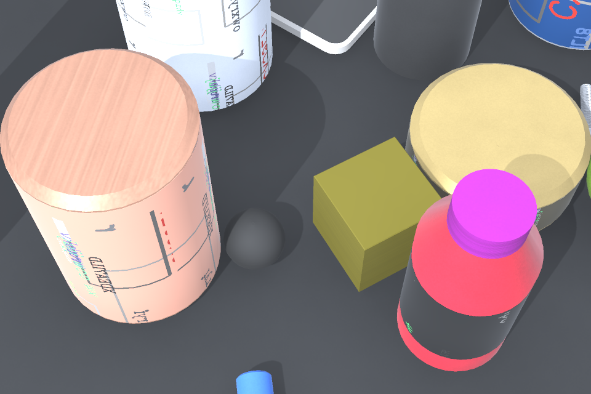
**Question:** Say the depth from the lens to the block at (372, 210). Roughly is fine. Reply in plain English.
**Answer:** 38 cm from the camera.

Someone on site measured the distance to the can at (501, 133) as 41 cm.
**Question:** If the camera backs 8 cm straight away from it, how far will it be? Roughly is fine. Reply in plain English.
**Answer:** It works out to 49 cm.

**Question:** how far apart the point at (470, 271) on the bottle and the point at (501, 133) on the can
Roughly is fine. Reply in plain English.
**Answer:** I get 11 cm.

